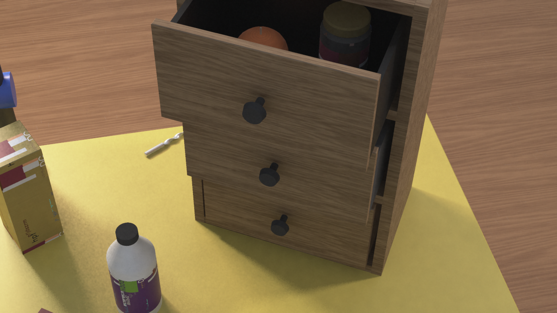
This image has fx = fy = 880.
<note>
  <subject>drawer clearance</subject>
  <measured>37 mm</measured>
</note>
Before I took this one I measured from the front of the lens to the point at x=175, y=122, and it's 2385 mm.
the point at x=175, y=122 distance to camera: 2385 mm.
